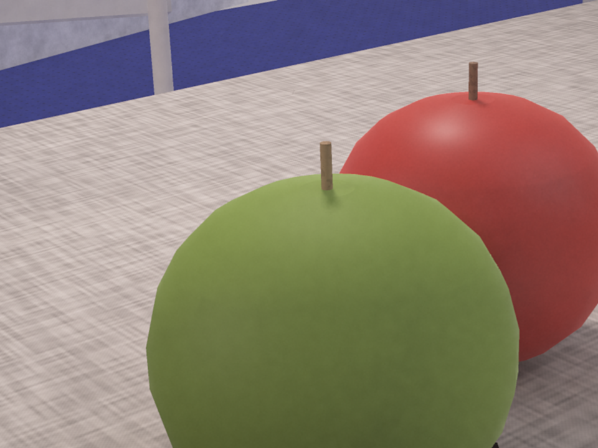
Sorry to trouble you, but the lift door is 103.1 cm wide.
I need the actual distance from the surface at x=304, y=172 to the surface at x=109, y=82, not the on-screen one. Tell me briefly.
About 390.2 cm.
